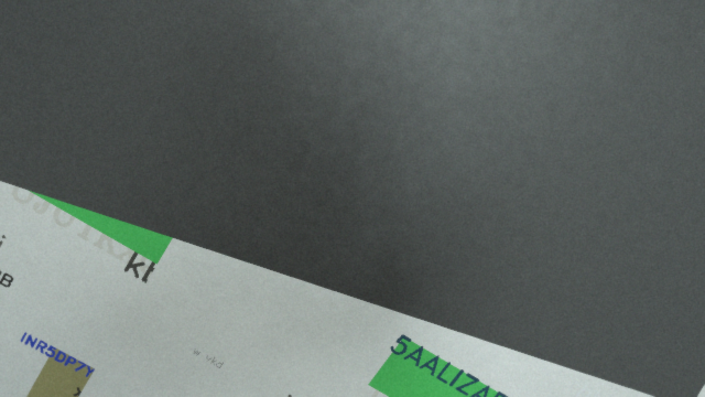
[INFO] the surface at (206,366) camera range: 24 cm
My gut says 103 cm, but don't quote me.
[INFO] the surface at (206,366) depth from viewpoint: 24 cm
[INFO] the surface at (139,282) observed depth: 23 cm
